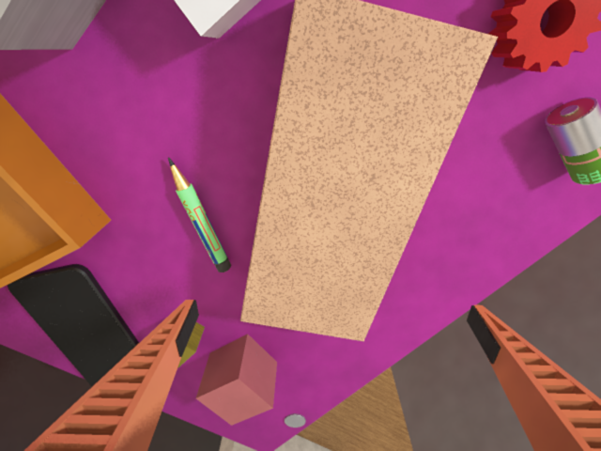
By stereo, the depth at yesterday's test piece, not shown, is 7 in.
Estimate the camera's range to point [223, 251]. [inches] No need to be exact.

10

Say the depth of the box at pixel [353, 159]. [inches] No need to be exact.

7

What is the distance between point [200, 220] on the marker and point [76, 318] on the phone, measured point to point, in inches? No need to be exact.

6

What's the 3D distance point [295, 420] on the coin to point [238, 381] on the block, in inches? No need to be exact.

6

